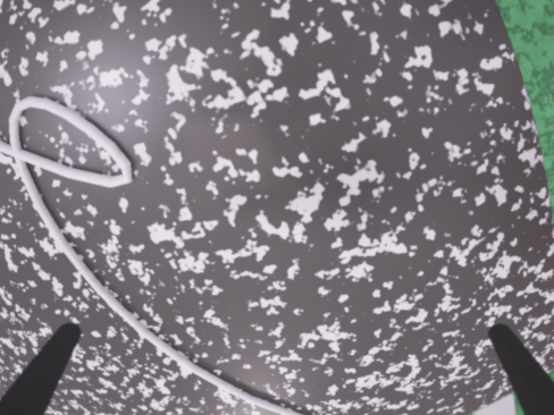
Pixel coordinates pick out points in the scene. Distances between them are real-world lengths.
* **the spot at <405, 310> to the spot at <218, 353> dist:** 9.3 cm
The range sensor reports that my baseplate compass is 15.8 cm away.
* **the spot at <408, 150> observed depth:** 13.1 cm
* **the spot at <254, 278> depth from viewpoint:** 15.6 cm
